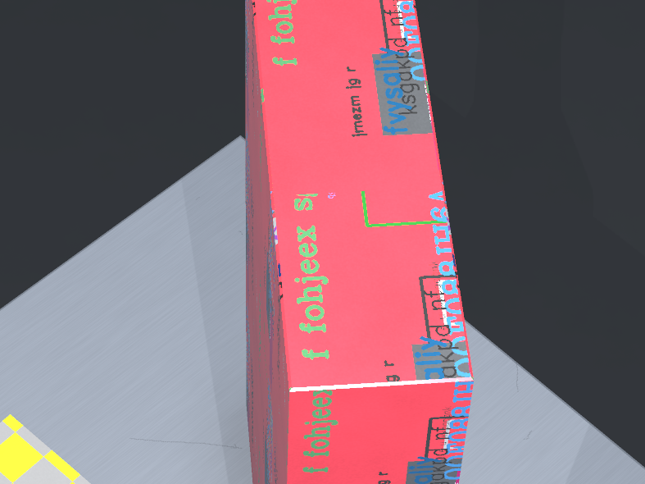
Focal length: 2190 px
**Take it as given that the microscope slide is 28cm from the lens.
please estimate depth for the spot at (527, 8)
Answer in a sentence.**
The spot at (527, 8) sits about 230.1cm away.

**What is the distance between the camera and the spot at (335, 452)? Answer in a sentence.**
The camera is 66.3cm from the spot at (335, 452).

